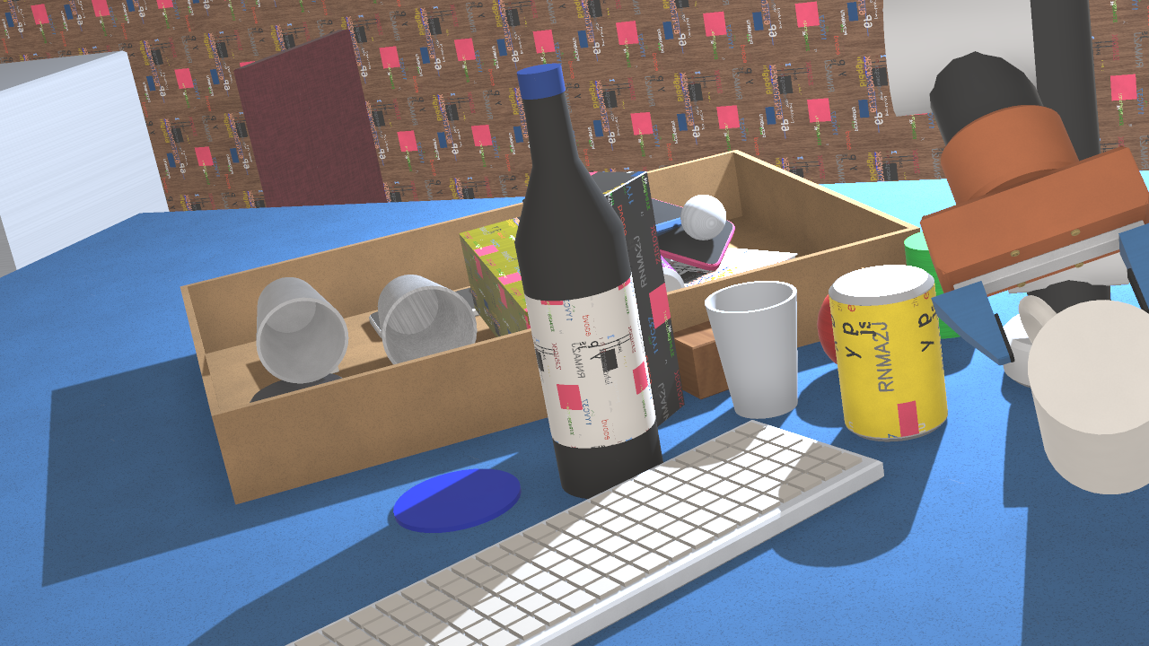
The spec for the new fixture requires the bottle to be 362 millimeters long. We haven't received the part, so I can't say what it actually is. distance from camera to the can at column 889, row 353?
1088 millimeters.
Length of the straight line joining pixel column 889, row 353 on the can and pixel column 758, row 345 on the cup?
112 millimeters.
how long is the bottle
296 millimeters.
